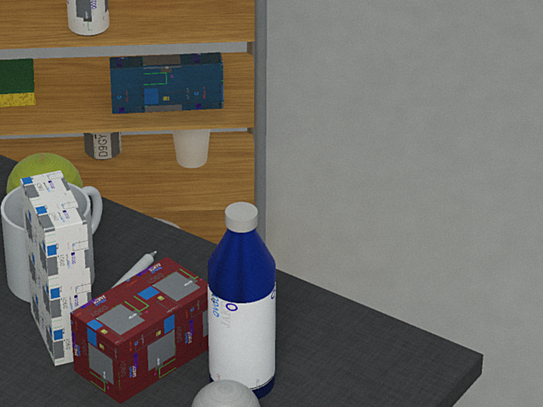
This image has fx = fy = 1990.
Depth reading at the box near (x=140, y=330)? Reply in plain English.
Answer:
Relative to the camera, the box near (x=140, y=330) sits at a depth of 6.2 feet.
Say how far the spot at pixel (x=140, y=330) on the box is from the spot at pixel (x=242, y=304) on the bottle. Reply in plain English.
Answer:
The vector from the spot at pixel (x=140, y=330) on the box to the spot at pixel (x=242, y=304) on the bottle has a length of 0.4 feet.
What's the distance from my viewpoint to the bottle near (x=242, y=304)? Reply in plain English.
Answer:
The scene depth at the bottle near (x=242, y=304) is 6.1 feet.
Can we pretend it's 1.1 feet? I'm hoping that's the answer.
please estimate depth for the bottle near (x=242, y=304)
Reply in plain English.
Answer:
Measured from the camera, the bottle near (x=242, y=304) is 6.1 feet away.
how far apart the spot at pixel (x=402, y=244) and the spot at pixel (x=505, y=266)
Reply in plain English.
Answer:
The distance from the spot at pixel (x=402, y=244) to the spot at pixel (x=505, y=266) is 0.6 feet.
